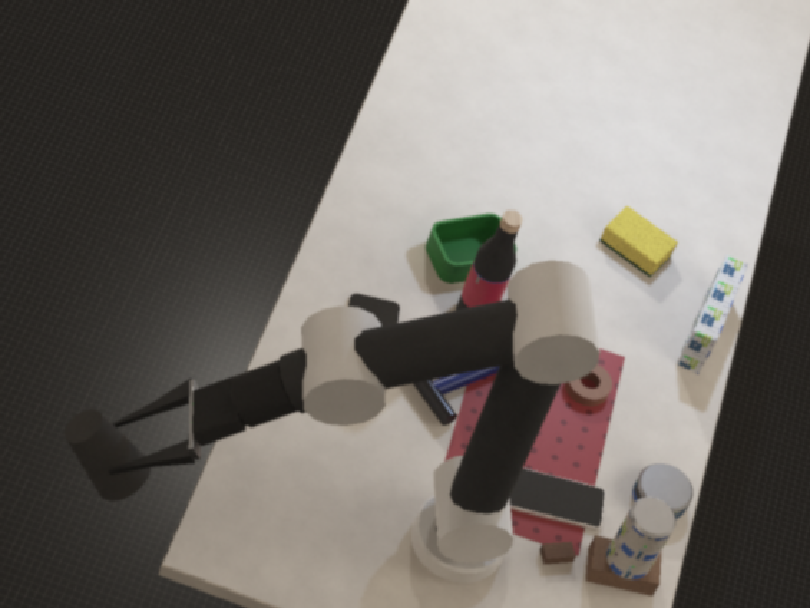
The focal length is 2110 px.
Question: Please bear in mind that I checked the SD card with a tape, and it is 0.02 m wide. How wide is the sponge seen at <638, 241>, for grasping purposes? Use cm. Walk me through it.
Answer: Distance ≈ 337.3 cm
Edge pixels: (625, 259), (652, 222)
Size in pixels = √((652 − 625)² + (259 − 222)²) = 46 px
Actual size = distance × size in pixels ÷ focal length = 337.3 × 46 ÷ 2110 = 7.4 cm
